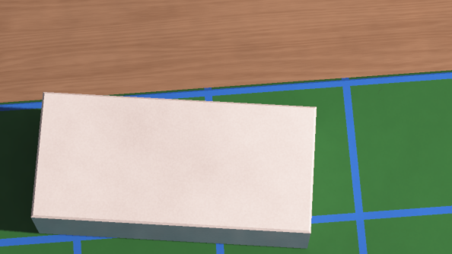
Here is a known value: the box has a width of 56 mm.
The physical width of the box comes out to 56 mm.
